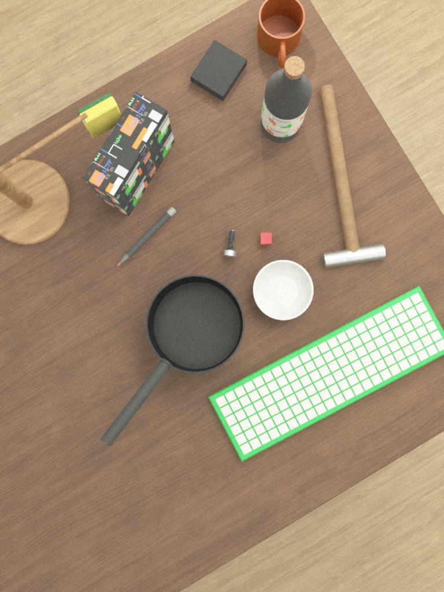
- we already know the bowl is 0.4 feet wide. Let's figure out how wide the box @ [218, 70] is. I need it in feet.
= 0.3
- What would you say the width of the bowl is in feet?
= 0.4
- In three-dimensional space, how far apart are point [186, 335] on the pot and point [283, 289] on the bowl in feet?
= 0.7
